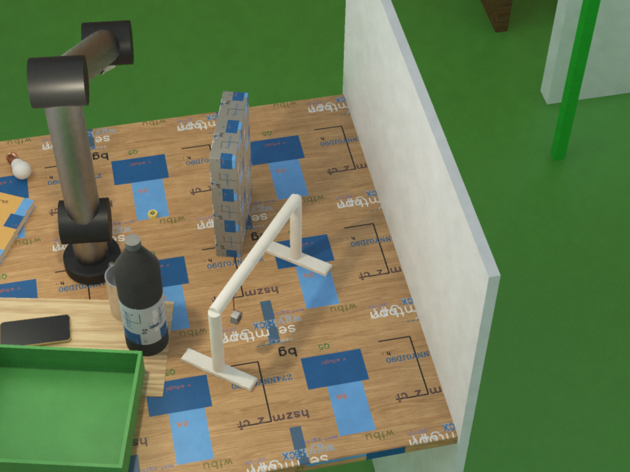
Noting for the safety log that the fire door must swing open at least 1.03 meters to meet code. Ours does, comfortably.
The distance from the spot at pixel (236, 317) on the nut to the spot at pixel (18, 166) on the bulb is 0.71 meters.
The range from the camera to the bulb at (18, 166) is 2.86 meters.
